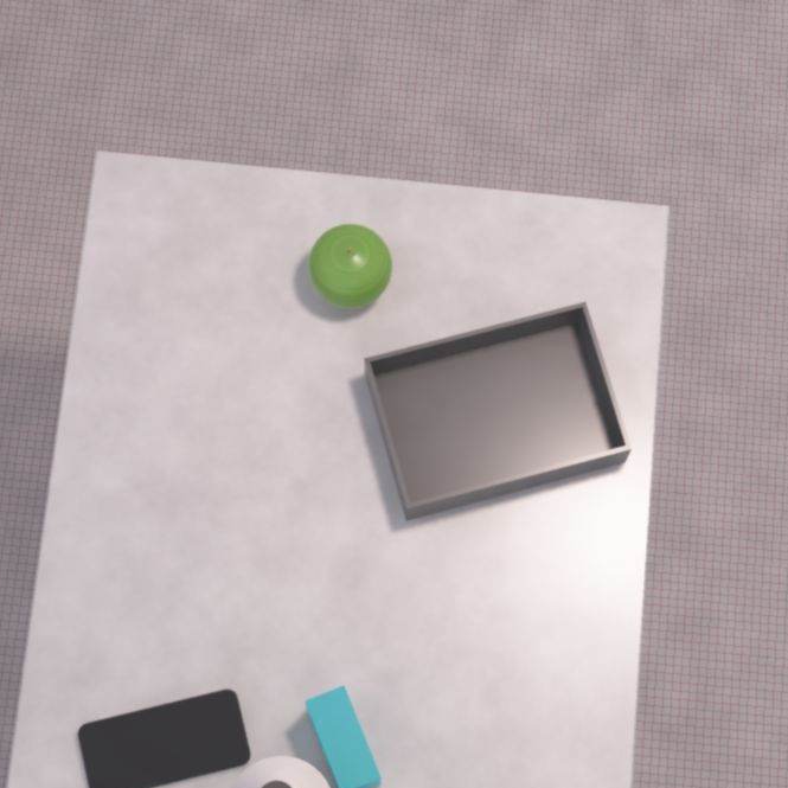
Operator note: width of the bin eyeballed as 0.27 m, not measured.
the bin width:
0.23 m
